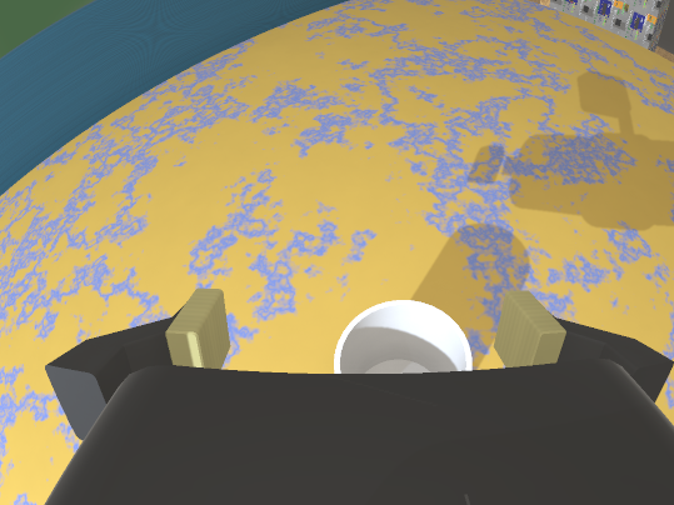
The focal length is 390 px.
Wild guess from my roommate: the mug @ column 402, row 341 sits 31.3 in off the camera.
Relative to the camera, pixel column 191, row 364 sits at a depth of 3.7 in.
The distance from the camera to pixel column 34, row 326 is 12.5 in.
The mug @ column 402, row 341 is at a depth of 9.4 in.
